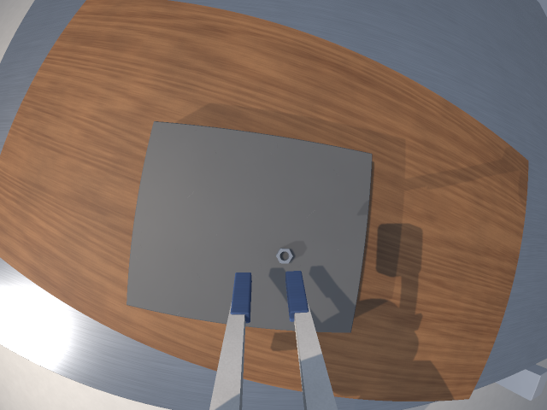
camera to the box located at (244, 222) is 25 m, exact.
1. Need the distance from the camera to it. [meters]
I think there's been a mix-up: it looks like 0.181 m, not 25 m.
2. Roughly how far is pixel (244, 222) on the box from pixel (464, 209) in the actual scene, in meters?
About 0.212 m.
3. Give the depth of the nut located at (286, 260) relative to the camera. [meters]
Roughly 0.177 m.
